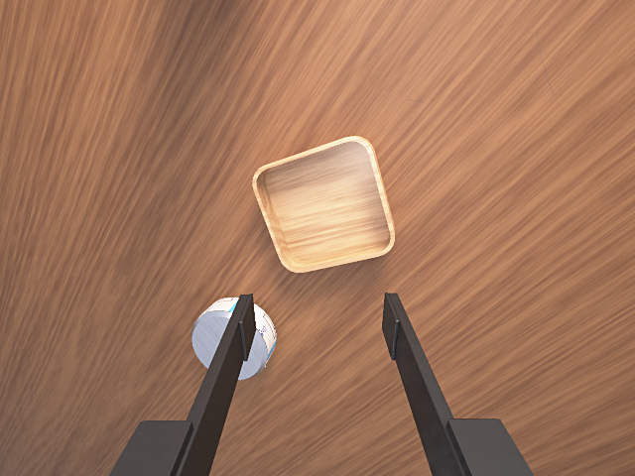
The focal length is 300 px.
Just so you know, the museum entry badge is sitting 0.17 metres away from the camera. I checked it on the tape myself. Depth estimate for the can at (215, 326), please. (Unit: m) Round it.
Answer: 0.3 metres
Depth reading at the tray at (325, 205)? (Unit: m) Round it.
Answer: 0.27 metres
